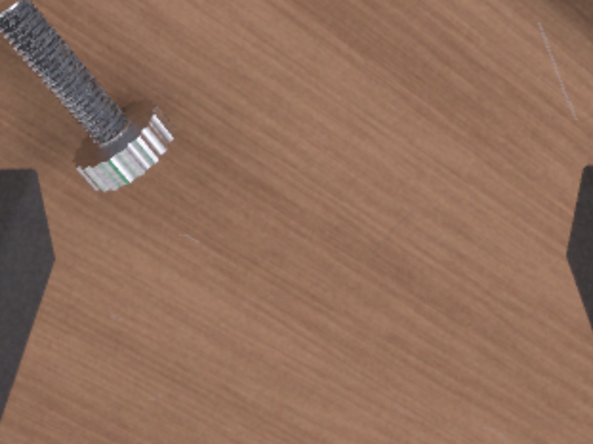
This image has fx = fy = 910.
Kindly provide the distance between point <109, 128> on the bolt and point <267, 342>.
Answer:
7.5 cm
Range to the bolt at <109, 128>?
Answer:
16.7 cm
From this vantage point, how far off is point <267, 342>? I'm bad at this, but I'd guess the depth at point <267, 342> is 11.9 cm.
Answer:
22 cm
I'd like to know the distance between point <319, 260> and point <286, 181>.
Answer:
2.3 cm
